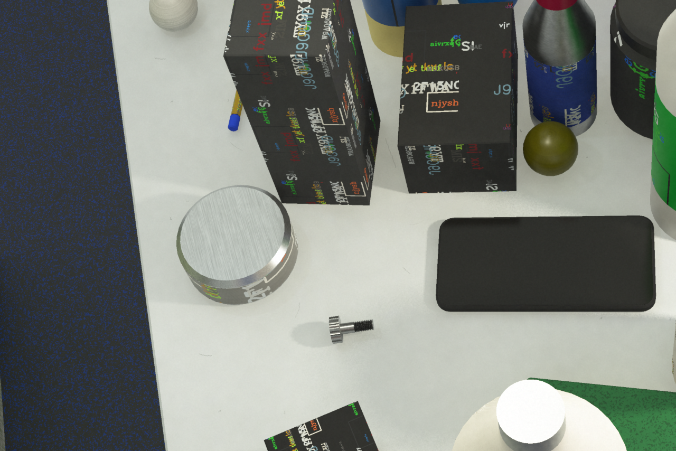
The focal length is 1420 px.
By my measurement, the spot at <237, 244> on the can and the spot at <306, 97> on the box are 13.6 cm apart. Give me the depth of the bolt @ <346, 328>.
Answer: 99 cm
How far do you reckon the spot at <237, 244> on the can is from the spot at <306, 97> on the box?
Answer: 13.6 cm
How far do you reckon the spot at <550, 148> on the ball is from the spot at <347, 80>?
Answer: 15.9 cm
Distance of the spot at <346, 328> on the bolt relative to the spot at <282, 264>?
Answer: 6.6 cm
